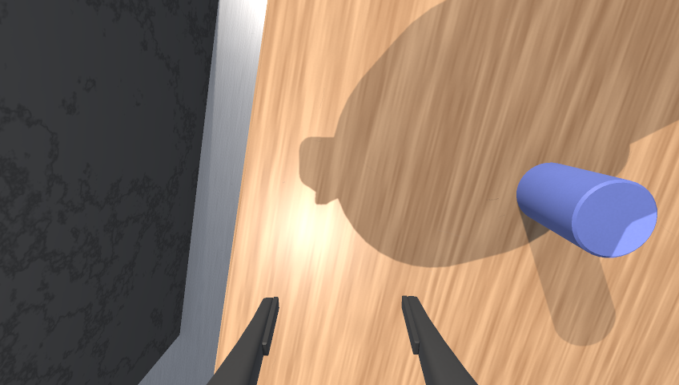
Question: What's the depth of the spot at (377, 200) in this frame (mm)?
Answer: ~186 millimeters

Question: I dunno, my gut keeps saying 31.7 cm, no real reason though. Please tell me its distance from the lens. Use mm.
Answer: ~186 millimeters

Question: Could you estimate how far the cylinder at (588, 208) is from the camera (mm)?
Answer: ~130 millimeters

